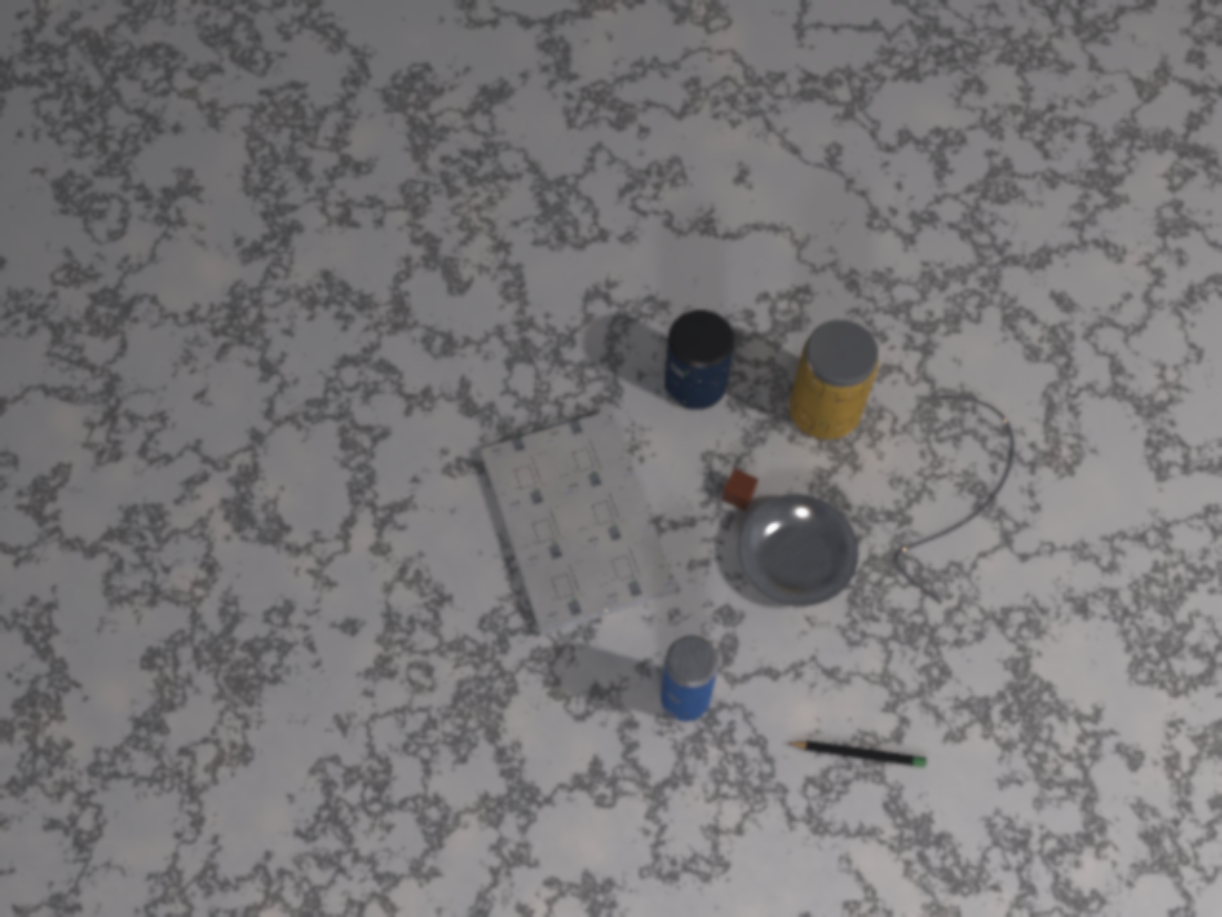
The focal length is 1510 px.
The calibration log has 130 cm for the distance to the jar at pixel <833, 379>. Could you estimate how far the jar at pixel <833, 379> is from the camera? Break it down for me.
Depth ≈ 130.0 cm (from the question)
So the depth is 130.0 cm.
